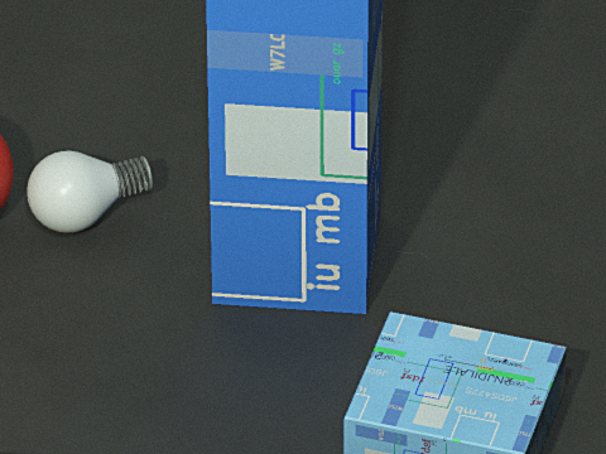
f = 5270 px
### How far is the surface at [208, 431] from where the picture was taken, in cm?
237 cm.

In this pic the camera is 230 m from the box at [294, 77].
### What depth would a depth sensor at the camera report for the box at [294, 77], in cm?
230 m can't be right. It looks like about 233 cm.

